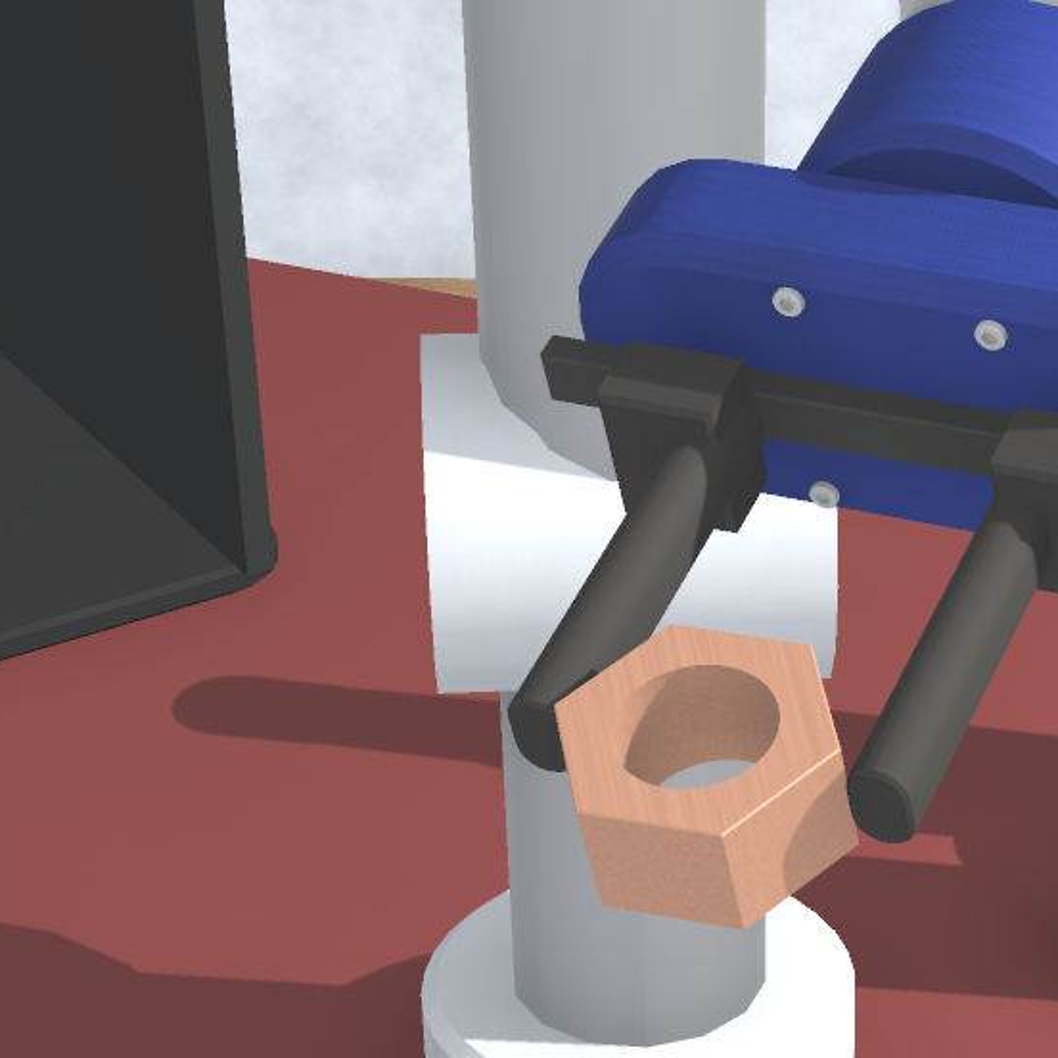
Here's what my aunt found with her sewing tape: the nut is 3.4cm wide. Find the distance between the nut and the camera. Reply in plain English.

The depth of the nut is 43.6cm.

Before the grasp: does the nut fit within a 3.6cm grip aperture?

Yes.

